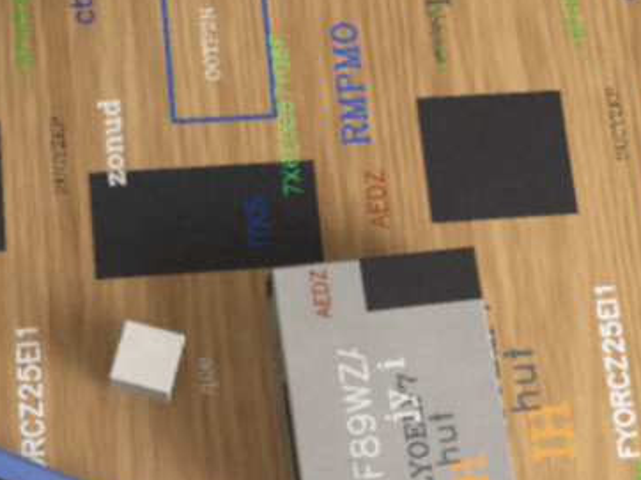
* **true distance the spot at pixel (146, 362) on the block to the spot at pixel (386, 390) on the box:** 79 mm
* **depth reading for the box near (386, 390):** 465 mm
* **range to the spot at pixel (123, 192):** 512 mm
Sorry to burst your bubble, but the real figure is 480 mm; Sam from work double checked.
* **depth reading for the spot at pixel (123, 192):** 480 mm
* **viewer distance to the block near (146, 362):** 446 mm
